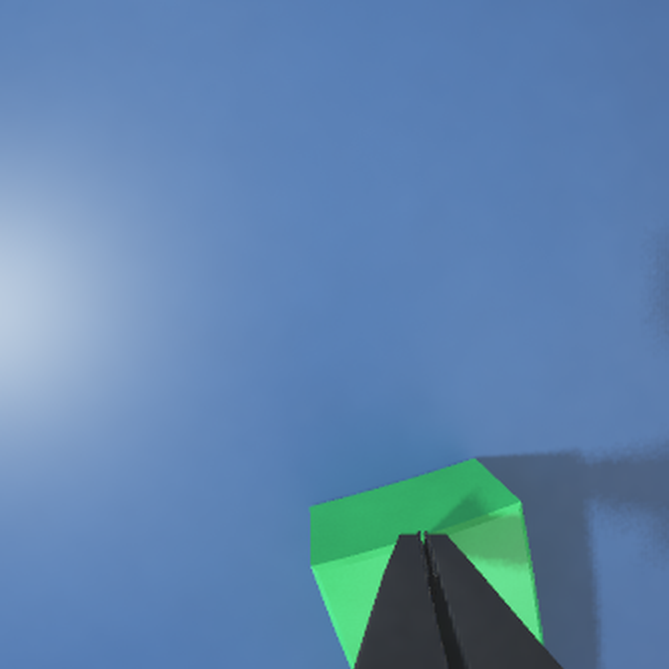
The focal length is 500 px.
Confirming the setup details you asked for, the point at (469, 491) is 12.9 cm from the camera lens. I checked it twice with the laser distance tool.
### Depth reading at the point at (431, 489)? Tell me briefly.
13.8 cm.

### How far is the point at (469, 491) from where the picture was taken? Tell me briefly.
Based on your figure, 12.9 cm.

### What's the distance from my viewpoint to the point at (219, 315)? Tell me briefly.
14.6 cm from the camera.

